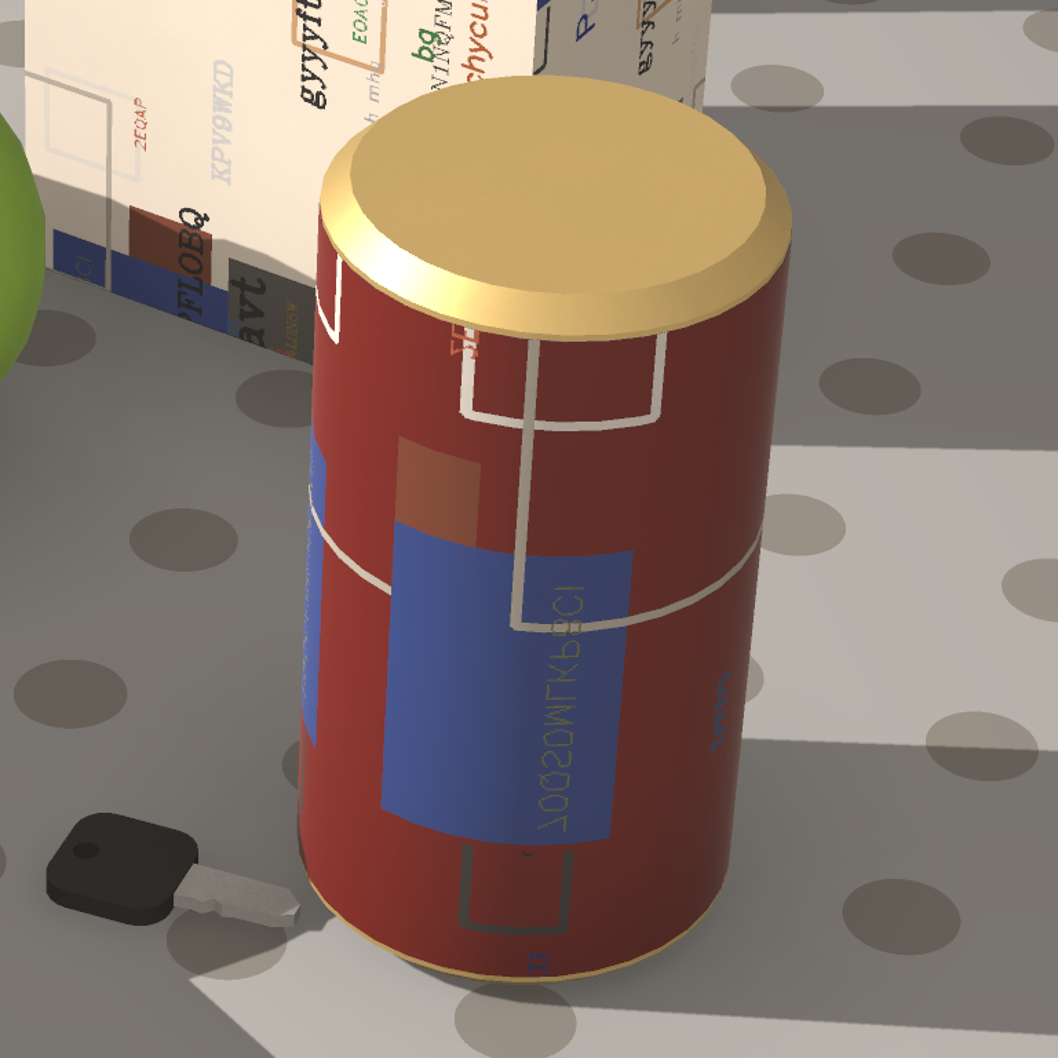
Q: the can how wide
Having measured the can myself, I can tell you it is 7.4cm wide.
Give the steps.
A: Actual size = 7.4 cm (given)
Answer: 7.4 cm
